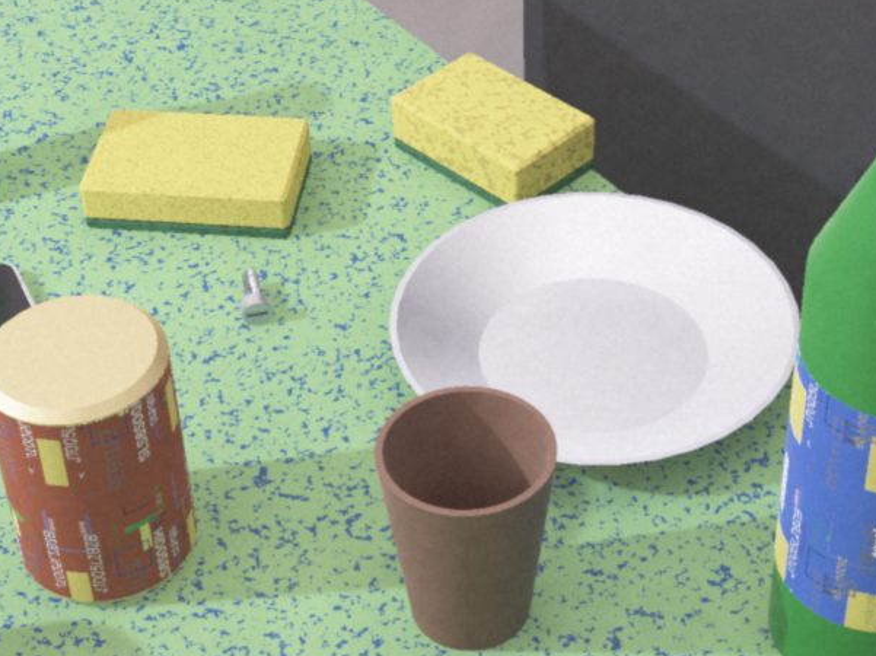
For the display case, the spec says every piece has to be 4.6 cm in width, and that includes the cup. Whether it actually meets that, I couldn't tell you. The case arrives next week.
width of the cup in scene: 6.1 cm
